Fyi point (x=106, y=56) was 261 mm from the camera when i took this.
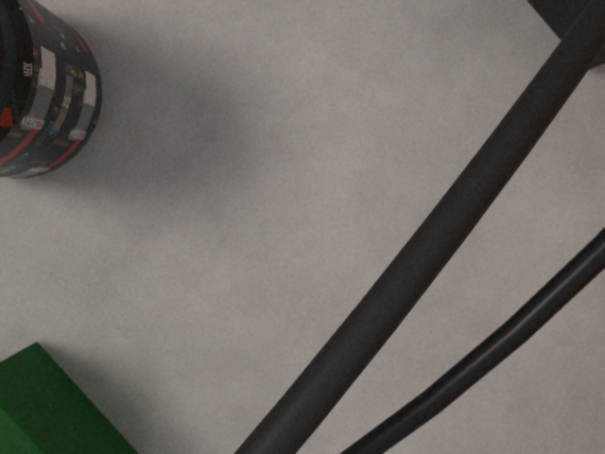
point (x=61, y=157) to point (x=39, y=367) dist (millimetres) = 74
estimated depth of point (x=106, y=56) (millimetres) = 261
